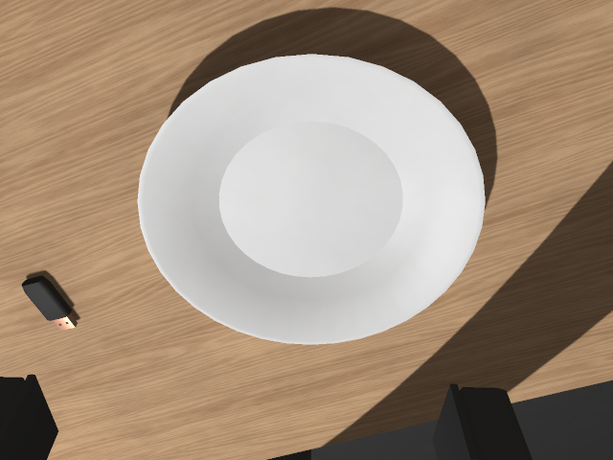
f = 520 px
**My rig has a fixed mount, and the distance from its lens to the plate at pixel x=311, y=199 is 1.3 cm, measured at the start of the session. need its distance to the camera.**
I think there's been a mix-up: it looks like 29.8 cm, not 1.3 cm.

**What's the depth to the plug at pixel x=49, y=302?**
33.9 cm

